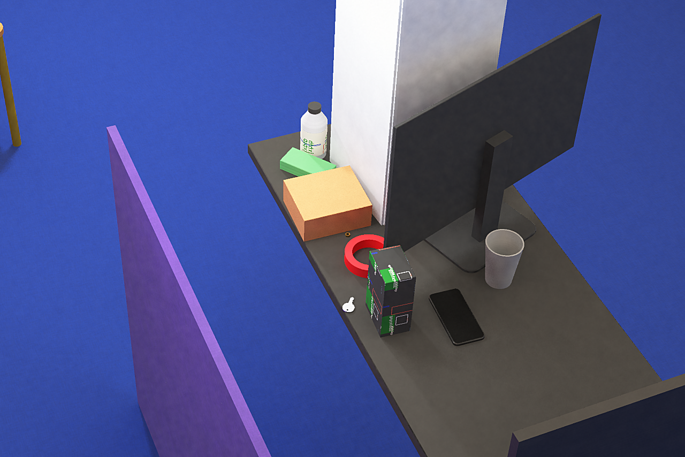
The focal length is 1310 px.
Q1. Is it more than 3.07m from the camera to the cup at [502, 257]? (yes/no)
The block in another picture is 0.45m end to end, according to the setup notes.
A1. No

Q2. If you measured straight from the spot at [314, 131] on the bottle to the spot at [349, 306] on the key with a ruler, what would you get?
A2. 0.46m

